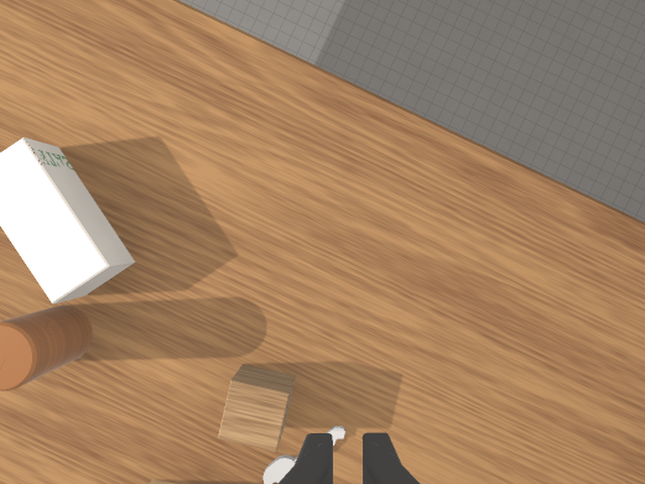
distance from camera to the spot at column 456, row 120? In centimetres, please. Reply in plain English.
The distance between the lens and the spot at column 456, row 120 is 98.1 centimetres.
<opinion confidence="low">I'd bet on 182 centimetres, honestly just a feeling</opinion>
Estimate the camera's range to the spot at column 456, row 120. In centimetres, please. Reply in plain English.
The camera is separated from the spot at column 456, row 120 by 98.1 centimetres.
